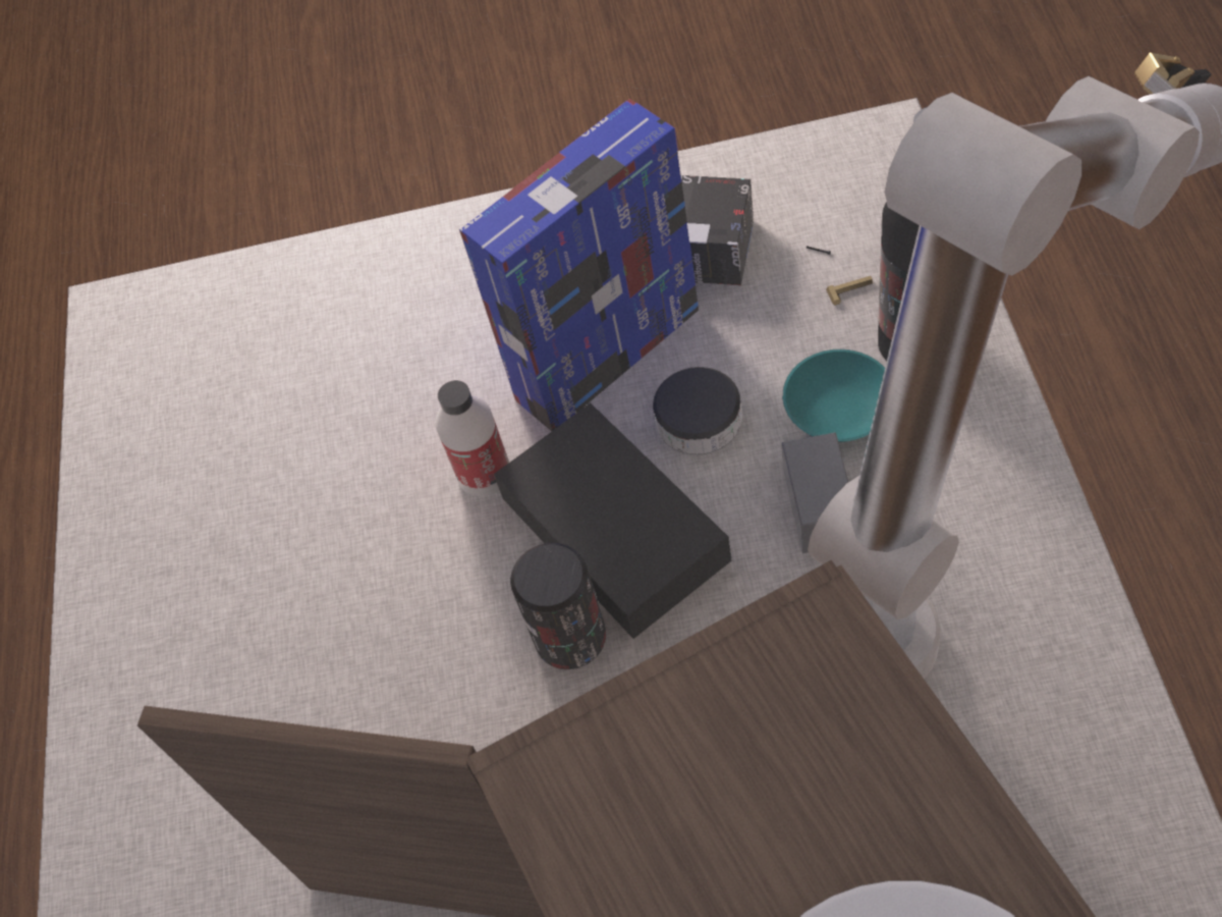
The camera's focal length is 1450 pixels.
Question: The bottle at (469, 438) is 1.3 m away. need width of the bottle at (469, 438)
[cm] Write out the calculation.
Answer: Distance = 130.0 cm (given)
Endpoints: (444, 447), (496, 428)
Size in the image = √((496 - 444)² + (447 - 428)²) = 55 px
Physical size = distance · size in the image / focal length = 130.0 · 55 / 1450 = 4.9 cm
